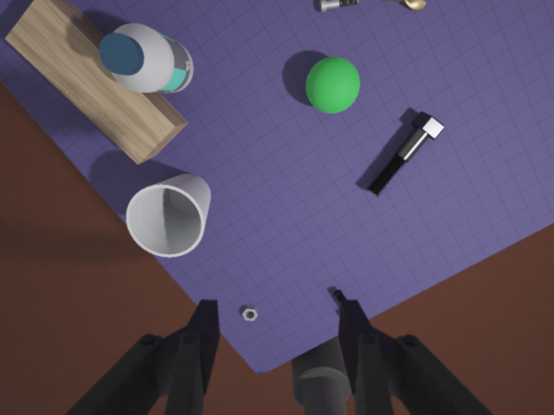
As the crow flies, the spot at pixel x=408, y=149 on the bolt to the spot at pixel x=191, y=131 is 25.6 centimeters.
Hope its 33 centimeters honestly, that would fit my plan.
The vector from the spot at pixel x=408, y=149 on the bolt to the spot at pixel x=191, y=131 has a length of 25.6 centimeters.
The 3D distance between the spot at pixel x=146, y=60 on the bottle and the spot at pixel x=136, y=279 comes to 125.8 centimeters.
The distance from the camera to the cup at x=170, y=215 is 40.7 centimeters.
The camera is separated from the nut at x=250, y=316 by 48.1 centimeters.
